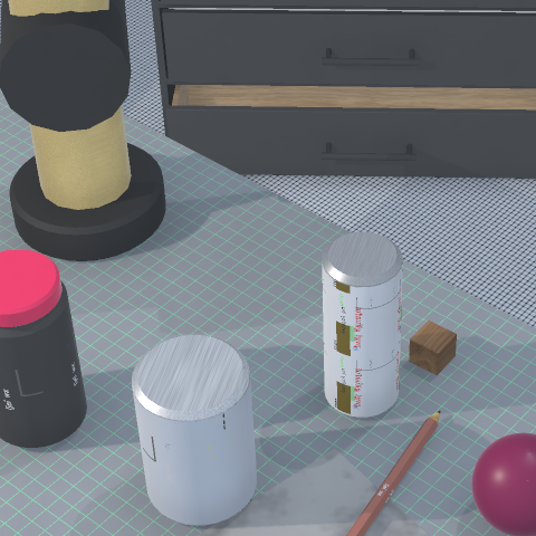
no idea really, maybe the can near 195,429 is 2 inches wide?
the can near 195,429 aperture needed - 3 inches
